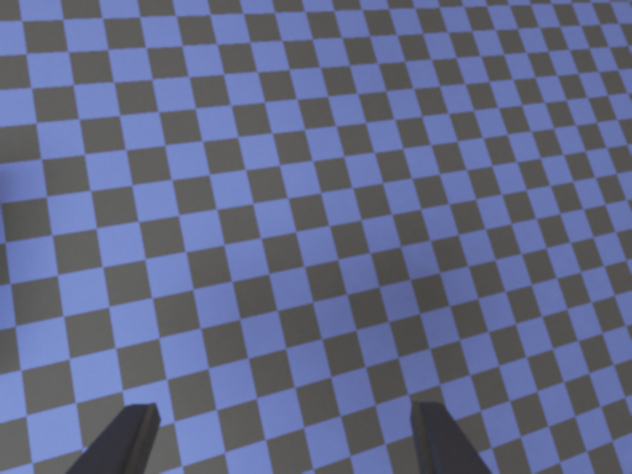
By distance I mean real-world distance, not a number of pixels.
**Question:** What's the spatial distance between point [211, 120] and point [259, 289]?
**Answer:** 0.095 meters.

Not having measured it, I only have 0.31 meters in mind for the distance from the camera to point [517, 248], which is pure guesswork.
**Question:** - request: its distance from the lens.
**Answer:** 0.282 meters.

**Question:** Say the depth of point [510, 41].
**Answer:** 0.323 meters.

